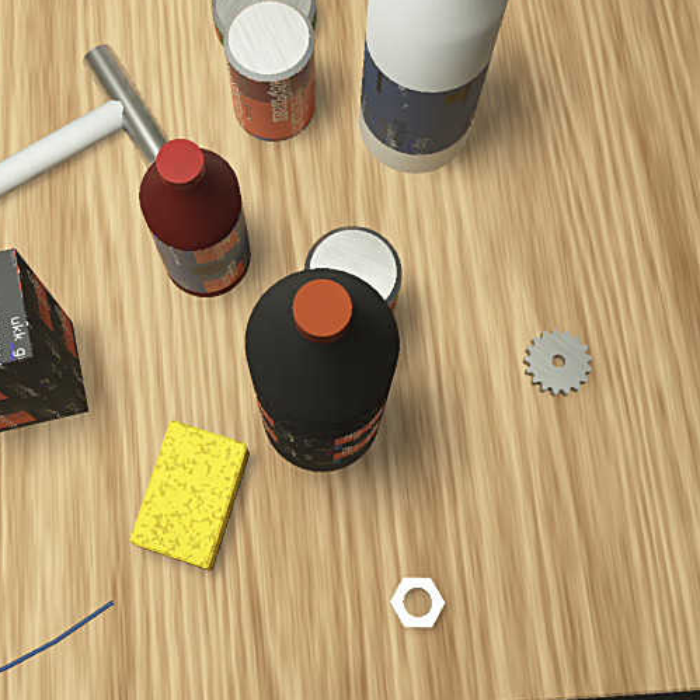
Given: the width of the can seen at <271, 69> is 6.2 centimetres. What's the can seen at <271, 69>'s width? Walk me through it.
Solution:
Physical span: about 6.2 cm, as given
So the width is 6.2 cm.
